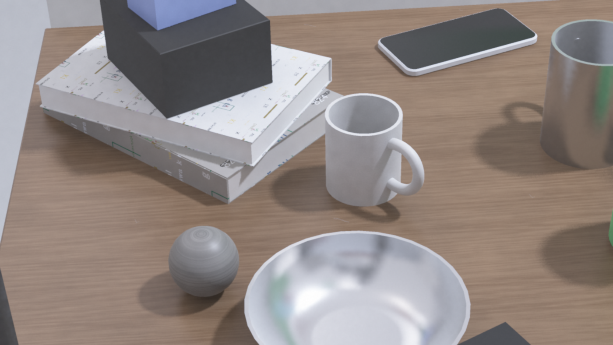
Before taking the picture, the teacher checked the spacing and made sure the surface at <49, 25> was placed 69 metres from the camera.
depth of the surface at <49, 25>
I think there's been a mix-up: it looks like 3.242 metres, not 69 metres.

